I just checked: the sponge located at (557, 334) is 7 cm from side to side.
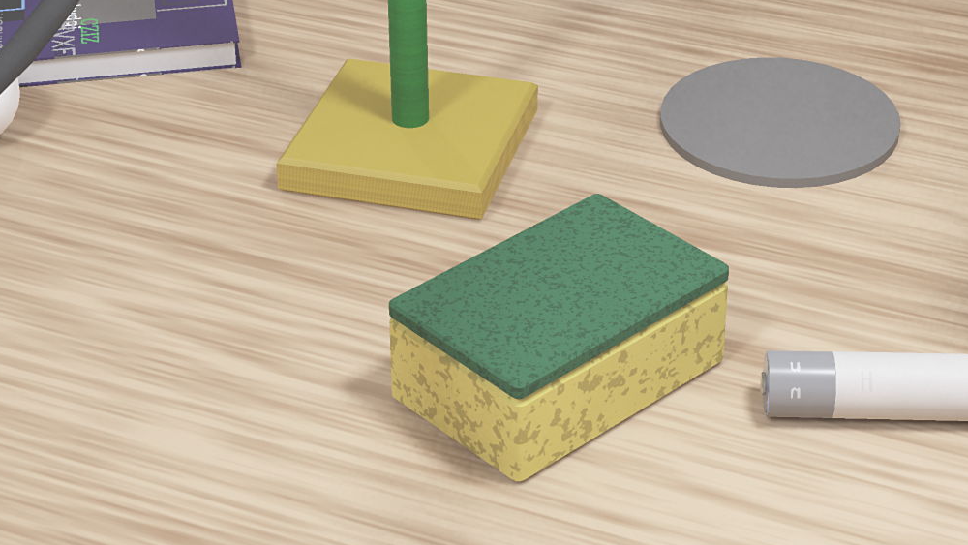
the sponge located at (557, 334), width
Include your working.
Physical span ≈ 7.0 cm (as stated)
There's nothing to calculate: the width is 7.0 cm.
